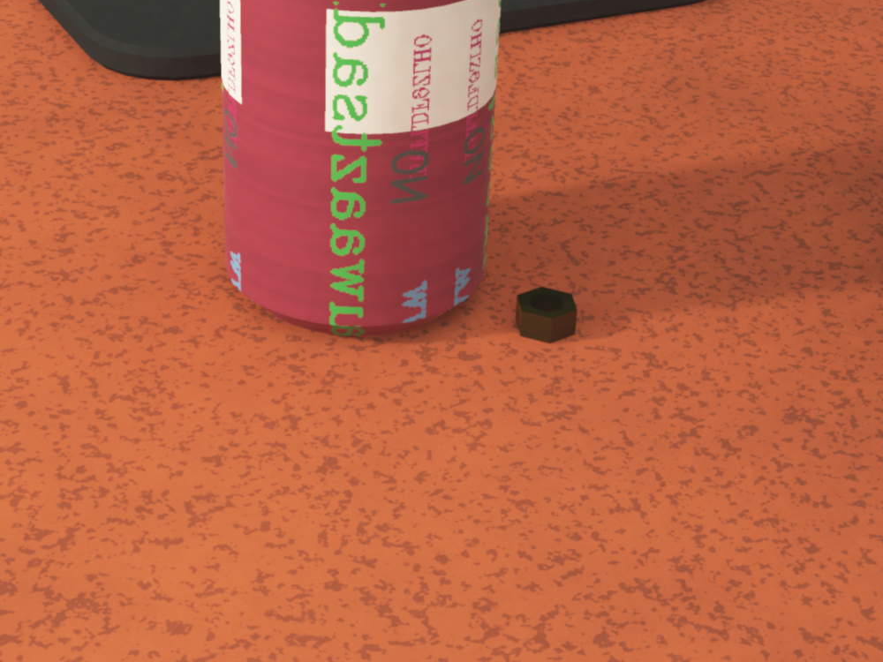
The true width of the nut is 1.4 cm.
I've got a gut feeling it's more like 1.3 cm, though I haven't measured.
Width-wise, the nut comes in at 1.4 cm.
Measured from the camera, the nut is 42.9 cm away.
